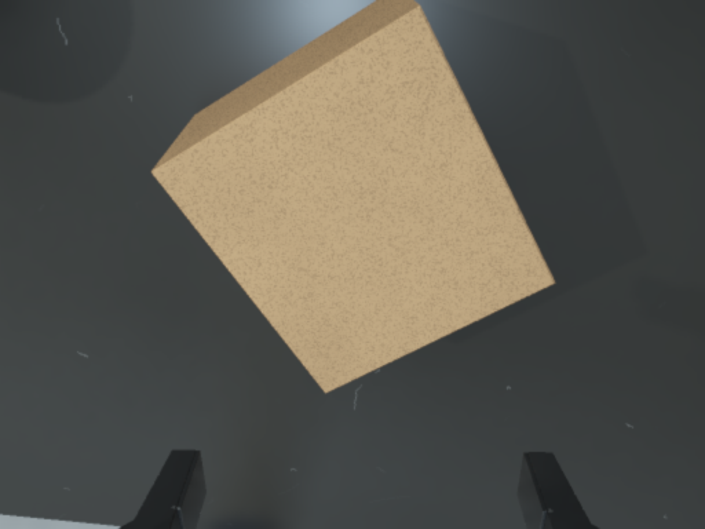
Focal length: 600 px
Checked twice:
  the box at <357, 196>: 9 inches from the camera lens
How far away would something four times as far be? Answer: 36 inches
